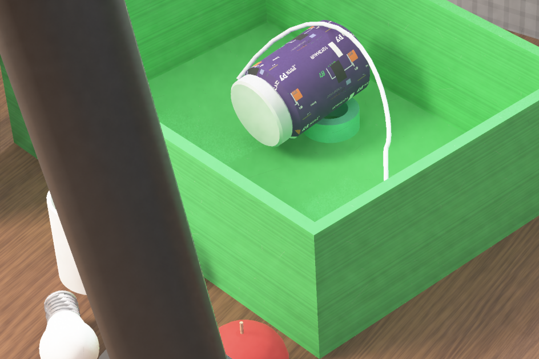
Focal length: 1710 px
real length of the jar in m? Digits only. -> 0.12
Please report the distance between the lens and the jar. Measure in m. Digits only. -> 1.44
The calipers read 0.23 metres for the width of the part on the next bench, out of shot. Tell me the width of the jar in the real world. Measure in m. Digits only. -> 0.07
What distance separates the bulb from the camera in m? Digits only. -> 1.25
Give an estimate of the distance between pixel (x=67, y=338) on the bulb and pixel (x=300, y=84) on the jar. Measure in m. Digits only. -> 0.32
